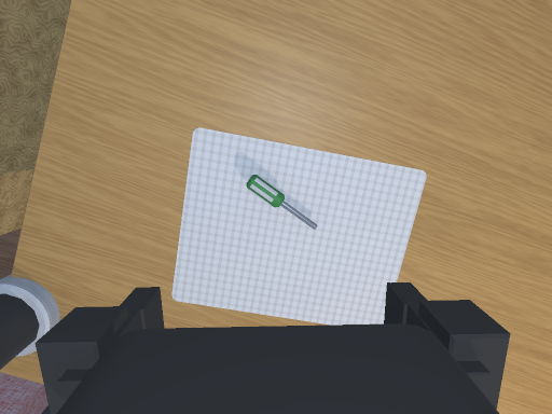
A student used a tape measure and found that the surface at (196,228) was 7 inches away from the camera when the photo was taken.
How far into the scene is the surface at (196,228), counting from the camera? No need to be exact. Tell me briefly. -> Along the camera's viewing axis, the surface at (196,228) is 7 inches out.
